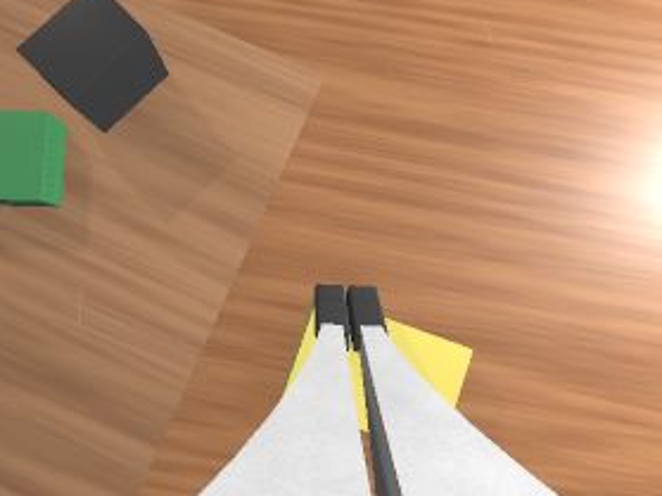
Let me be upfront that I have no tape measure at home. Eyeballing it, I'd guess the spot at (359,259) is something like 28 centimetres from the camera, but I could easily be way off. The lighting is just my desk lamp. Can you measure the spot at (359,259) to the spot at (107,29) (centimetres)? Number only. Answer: 13
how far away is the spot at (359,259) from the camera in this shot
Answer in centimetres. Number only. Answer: 21
